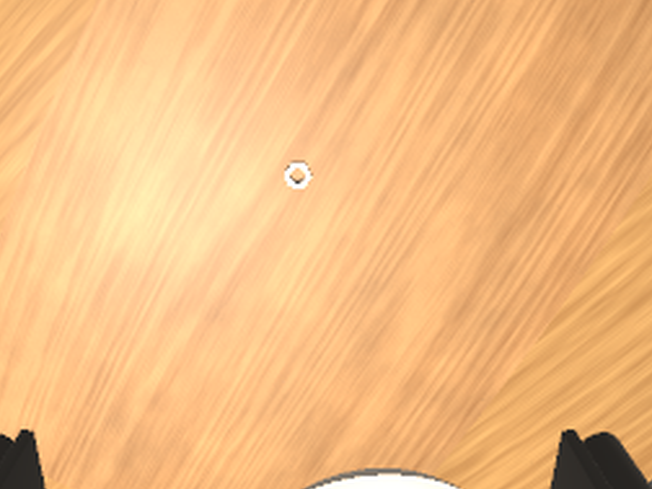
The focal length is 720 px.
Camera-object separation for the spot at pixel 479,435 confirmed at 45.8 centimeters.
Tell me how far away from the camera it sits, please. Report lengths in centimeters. From what you told me, 45.8 centimeters.
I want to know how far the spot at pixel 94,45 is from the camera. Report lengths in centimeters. The depth is 36.2 centimeters.
